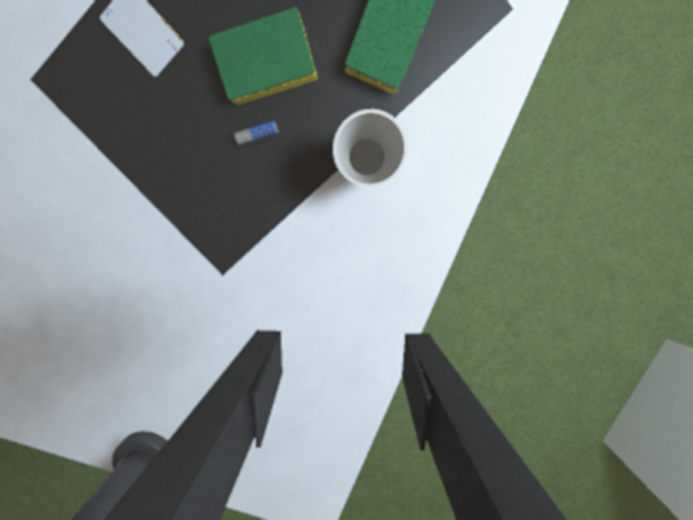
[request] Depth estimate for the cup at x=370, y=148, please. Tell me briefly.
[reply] The distance from the camera to the cup at x=370, y=148 is 41.5 cm.
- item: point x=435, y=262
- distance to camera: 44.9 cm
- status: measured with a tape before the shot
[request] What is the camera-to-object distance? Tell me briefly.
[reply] Measured from the camera, point x=435, y=262 is 44.9 cm away.
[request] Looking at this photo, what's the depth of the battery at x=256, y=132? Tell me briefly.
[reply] The battery at x=256, y=132 has a depth from the camera of 40.4 cm.
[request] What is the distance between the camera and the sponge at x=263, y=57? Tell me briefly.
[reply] The sponge at x=263, y=57 is at a depth of 37.3 cm.
